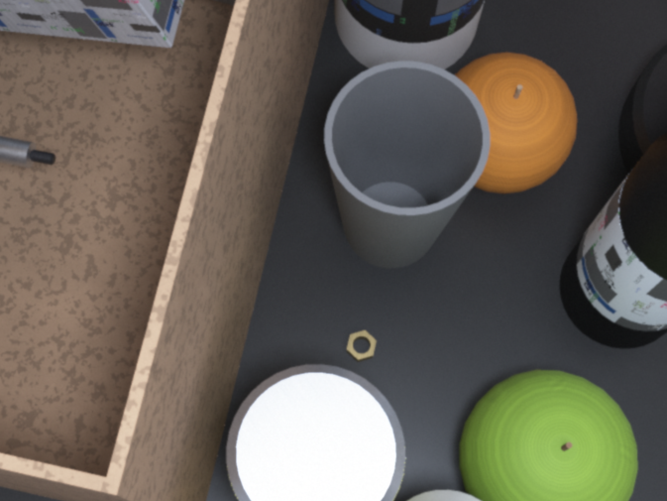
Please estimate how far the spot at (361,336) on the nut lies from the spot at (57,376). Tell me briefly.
Estimated: 15 centimeters.
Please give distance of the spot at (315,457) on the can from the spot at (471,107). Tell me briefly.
Approximately 16 centimeters.
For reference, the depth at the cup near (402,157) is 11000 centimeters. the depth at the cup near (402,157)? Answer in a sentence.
Roughly 54 centimeters. The 11000 centimeters figure must have the wrong number or unit.
